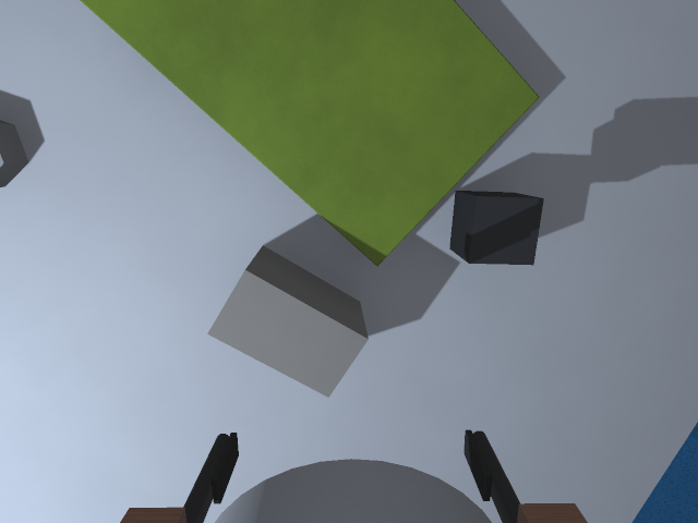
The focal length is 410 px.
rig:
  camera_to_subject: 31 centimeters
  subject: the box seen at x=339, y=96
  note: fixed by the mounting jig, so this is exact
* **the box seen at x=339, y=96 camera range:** 31 centimeters
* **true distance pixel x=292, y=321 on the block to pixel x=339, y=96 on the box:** 17.1 centimeters
